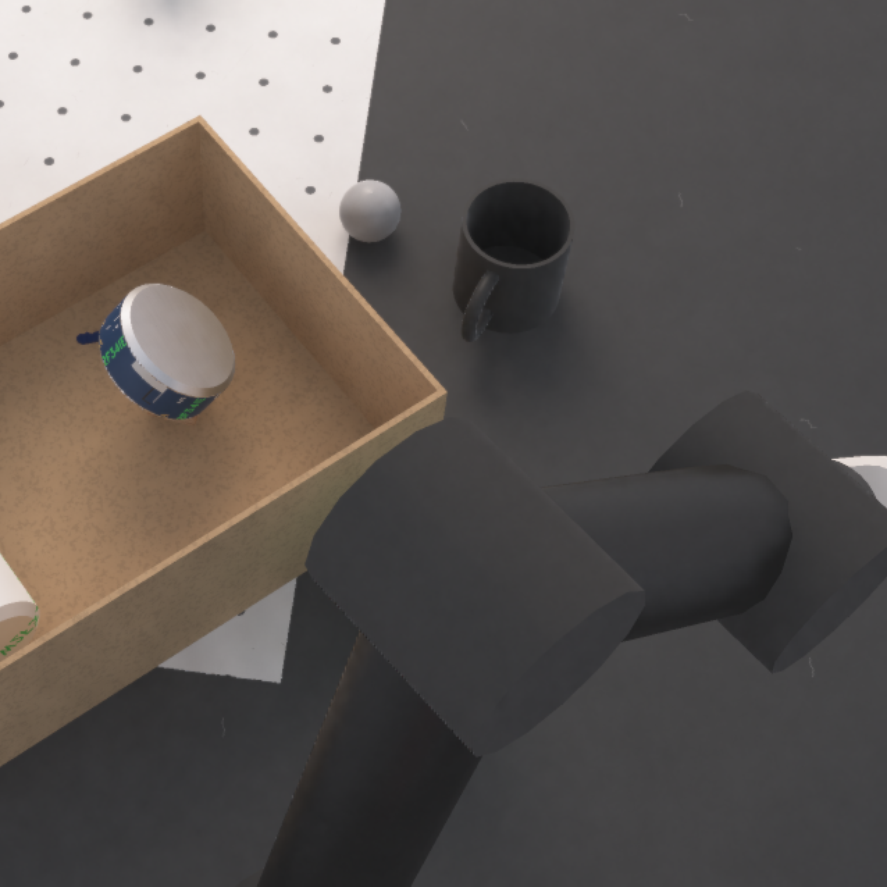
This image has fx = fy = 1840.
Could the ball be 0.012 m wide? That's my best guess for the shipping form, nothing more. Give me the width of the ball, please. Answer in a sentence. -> Width-wise, the ball comes in at 0.041 m.
